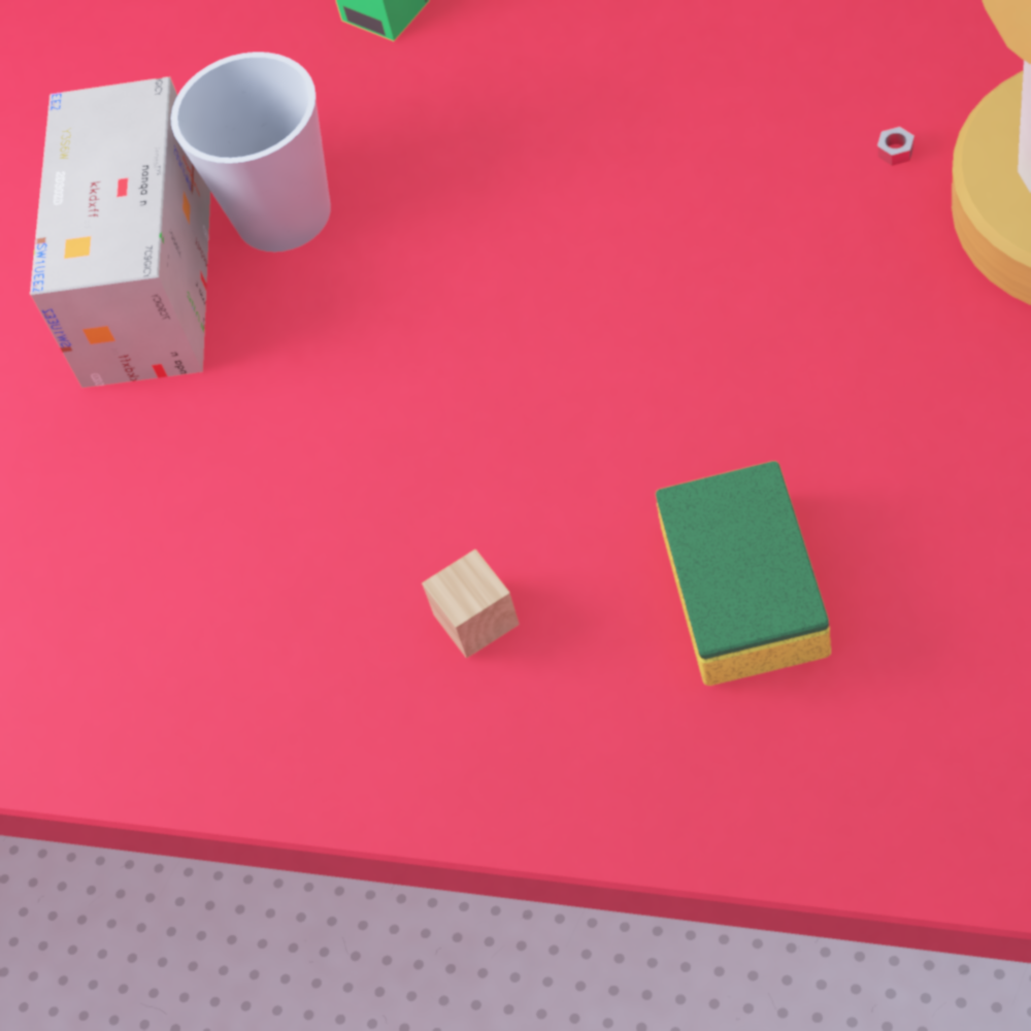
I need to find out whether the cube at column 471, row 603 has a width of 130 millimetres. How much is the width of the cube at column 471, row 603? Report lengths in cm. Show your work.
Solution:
Depth ≈ 94.1 cm
Opposite edges: (440, 623), (501, 583)
Size in the image = √((501 - 440)² + (623 - 583)²) = 73 px
Focal length ≈ 2160 px
True size = depth · size in the image / focal length = 94.1 · 73 / 2160 = 3.2 cm
